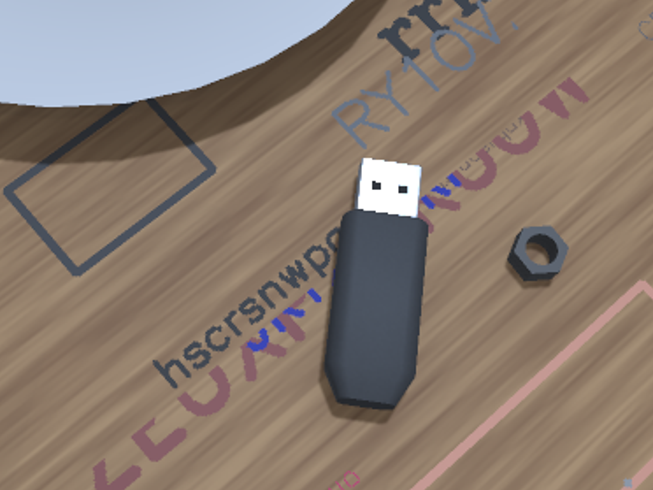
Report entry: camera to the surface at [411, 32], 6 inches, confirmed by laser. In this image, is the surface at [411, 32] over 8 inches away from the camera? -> no
